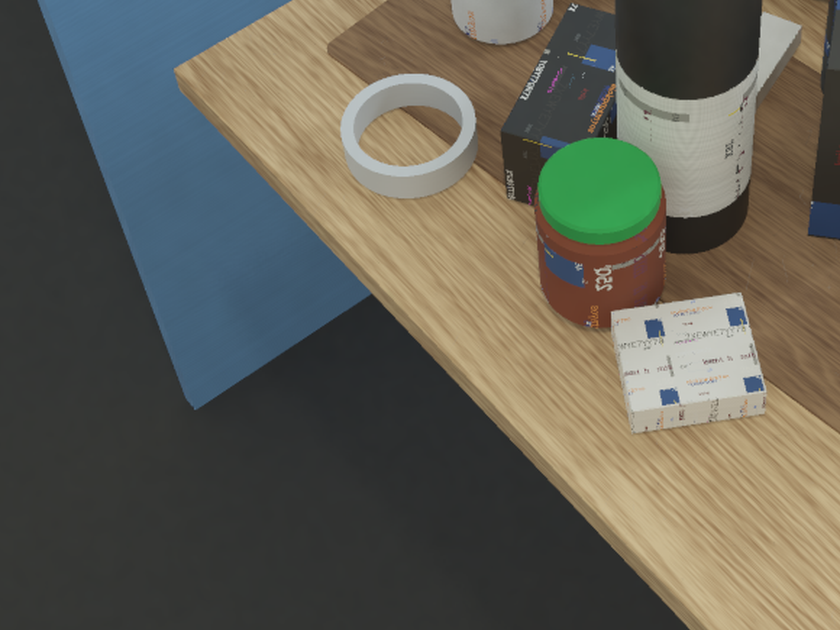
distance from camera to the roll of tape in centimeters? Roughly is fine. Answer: 130
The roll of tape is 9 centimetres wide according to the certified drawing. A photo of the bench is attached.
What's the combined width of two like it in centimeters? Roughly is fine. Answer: 18
